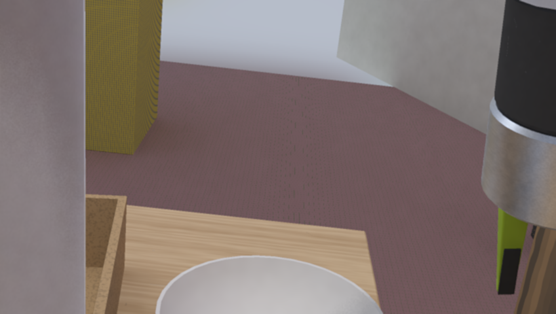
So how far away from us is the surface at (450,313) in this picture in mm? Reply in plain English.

I'd say 2296 millimetres.

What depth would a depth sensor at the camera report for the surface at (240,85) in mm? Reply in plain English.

4672 millimetres.

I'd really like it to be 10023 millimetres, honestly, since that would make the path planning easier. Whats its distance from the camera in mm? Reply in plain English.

Around 4672 millimetres.

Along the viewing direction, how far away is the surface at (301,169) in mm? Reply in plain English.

I'd say 3352 millimetres.

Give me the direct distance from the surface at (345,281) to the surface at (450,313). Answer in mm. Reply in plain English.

~1822 millimetres

